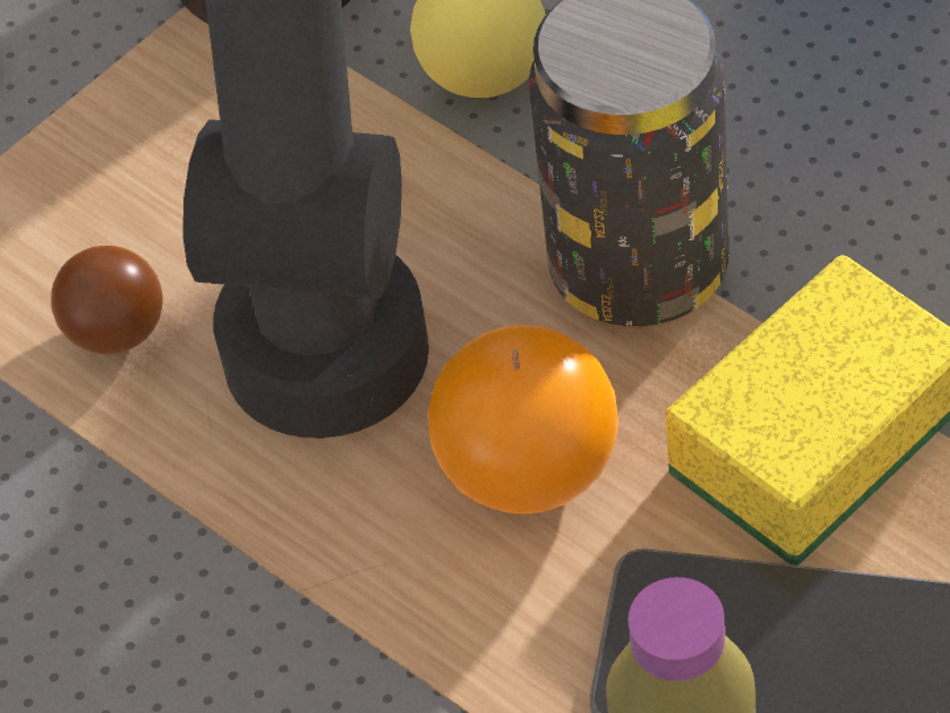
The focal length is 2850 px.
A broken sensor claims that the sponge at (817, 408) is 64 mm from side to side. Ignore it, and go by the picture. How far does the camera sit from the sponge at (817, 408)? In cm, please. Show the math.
Real size: about 7.5 cm
Opposite edges: (751, 336), (888, 479)
Apparent size = sqrt((888 - 751)^2 + (479 - 336)^2) = 198 px
Depth = focal length * real size / apparent size = 2850 * 7.5 / 198 = 108.0 cm
